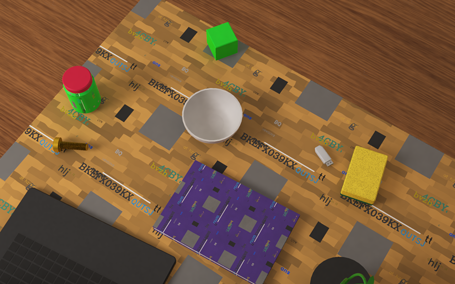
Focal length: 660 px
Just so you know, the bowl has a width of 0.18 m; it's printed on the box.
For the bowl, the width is 0.18 m.
